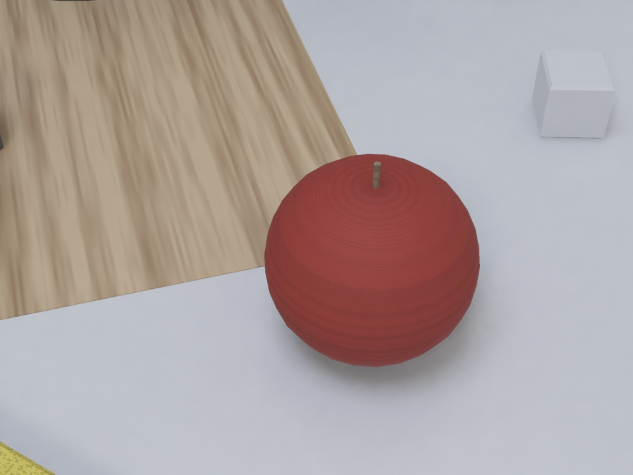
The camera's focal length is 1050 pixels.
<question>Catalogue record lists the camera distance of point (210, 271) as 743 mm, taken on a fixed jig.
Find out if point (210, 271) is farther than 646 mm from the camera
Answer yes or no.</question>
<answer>Yes.</answer>
